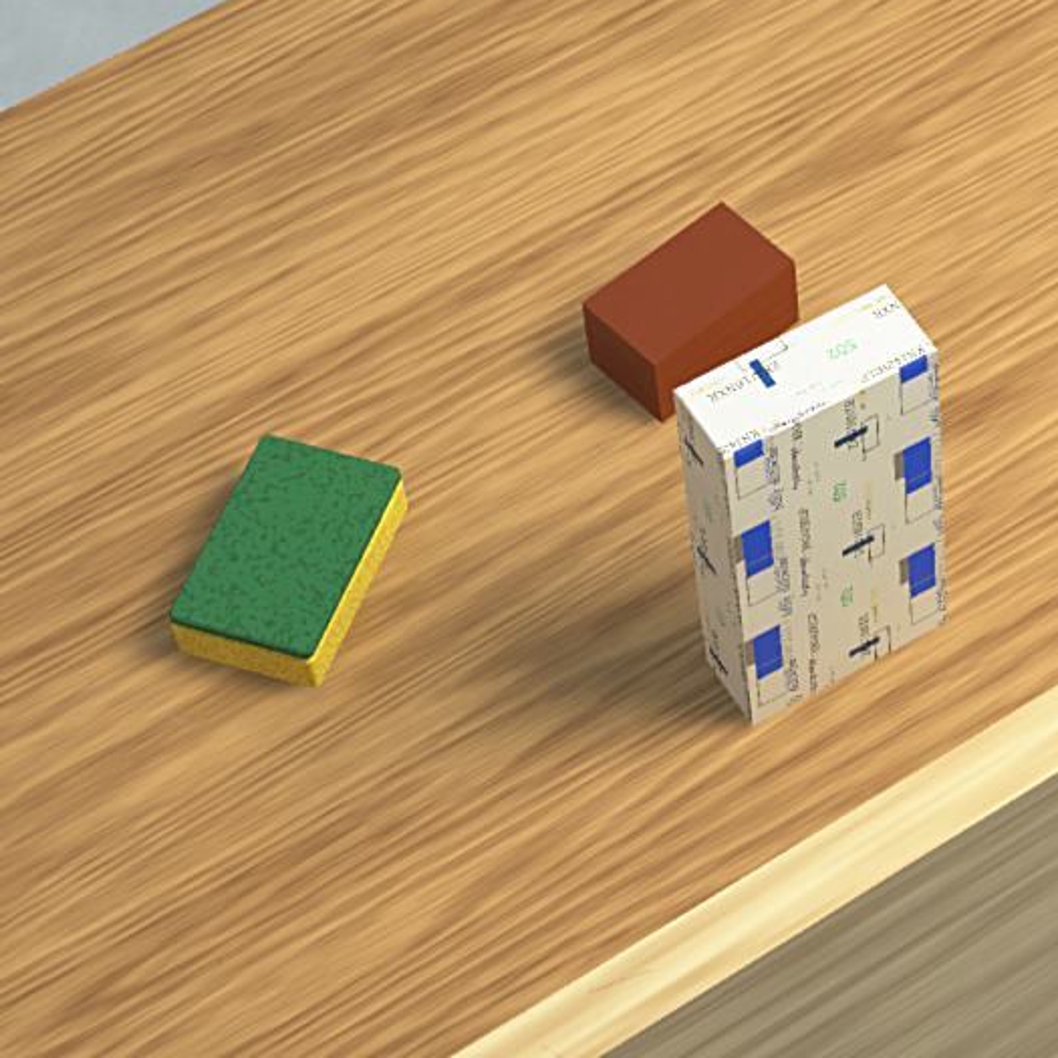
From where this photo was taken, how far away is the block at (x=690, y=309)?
1.66 m

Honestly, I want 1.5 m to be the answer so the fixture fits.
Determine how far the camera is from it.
1.66 m

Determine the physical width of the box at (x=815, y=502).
0.1 m

